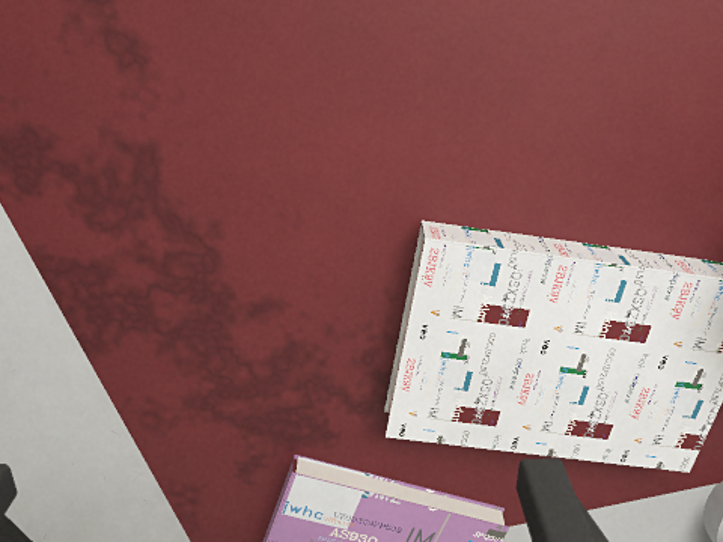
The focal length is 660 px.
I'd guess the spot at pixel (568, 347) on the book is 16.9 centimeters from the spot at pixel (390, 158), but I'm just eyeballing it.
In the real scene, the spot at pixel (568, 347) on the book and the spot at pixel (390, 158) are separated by 13.3 centimeters, point to point.
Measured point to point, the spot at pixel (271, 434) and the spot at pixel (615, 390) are 19.7 centimeters apart.
